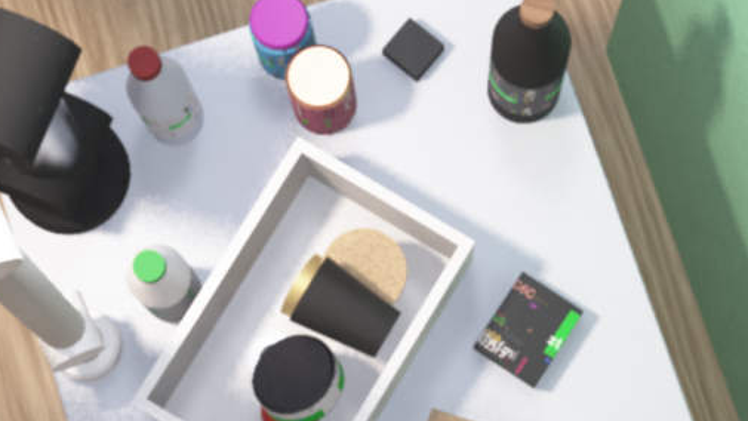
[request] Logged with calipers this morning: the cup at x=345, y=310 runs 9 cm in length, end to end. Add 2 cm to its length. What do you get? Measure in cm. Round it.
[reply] That comes to 11 cm.
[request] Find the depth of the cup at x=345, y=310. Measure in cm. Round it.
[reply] The camera is 192 cm from the cup at x=345, y=310.
